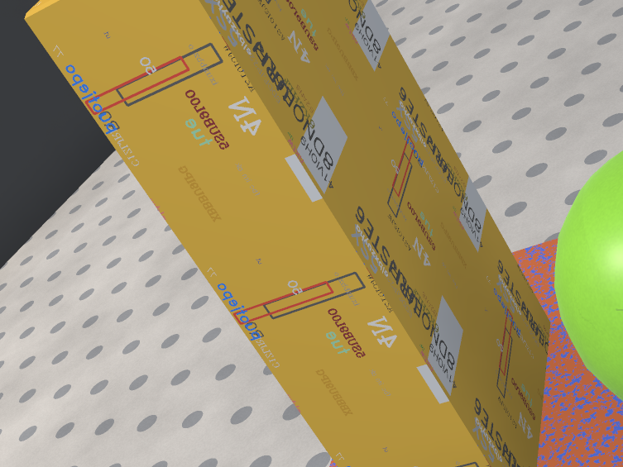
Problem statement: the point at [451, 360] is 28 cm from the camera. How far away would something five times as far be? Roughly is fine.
140 cm.
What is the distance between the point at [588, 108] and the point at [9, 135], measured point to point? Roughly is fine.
39 cm.
